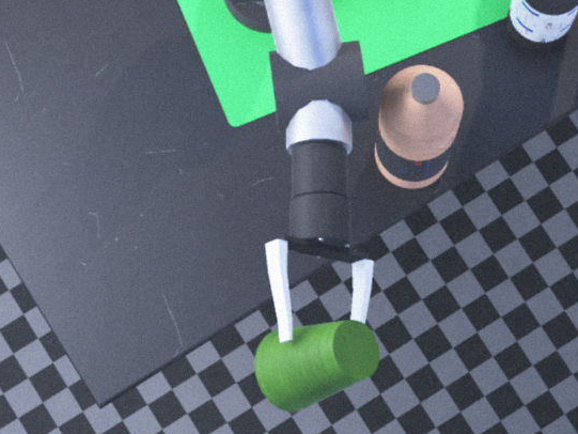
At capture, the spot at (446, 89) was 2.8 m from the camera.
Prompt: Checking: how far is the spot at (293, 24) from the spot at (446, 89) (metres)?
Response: 0.24 m

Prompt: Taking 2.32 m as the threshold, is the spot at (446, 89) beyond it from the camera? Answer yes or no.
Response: yes

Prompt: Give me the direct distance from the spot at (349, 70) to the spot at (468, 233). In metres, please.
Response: 1.54 m

